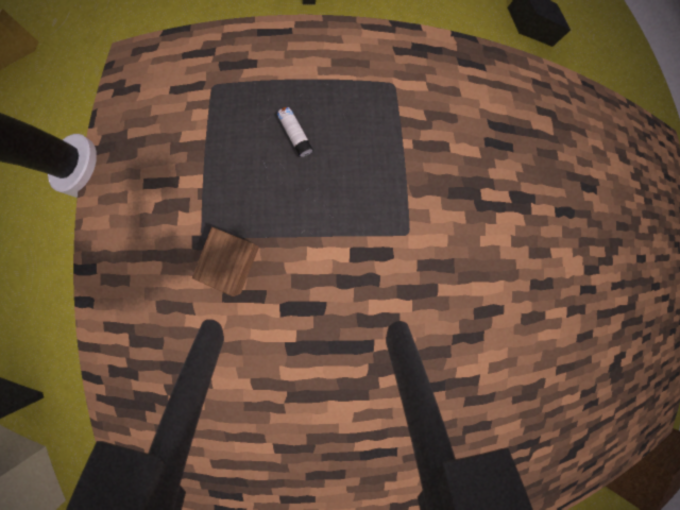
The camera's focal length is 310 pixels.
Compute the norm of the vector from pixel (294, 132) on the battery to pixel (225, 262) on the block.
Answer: They're about 17.3 centimetres apart.
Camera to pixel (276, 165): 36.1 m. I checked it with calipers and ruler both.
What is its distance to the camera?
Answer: Roughly 36.1 centimetres. The 36.1 m figure must have the wrong number or unit.
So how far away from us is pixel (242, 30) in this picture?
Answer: Pixel (242, 30) sits about 36.4 centimetres away.
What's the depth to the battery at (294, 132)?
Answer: Estimated at 34.7 centimetres.
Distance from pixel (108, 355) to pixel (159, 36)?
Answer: Approximately 49.2 centimetres.
